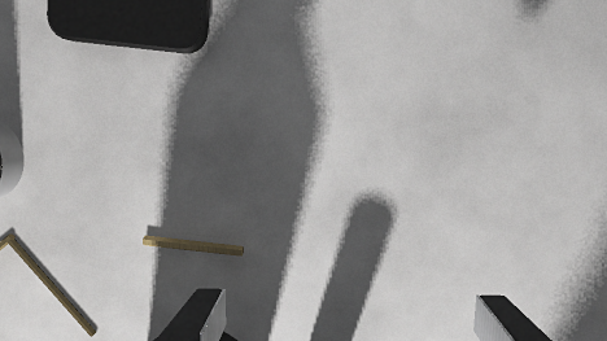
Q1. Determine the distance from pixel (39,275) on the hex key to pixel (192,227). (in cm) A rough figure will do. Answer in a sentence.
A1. The vector from pixel (39,275) on the hex key to pixel (192,227) has a length of 9 cm.

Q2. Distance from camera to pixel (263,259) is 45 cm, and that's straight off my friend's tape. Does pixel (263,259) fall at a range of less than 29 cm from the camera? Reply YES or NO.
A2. NO

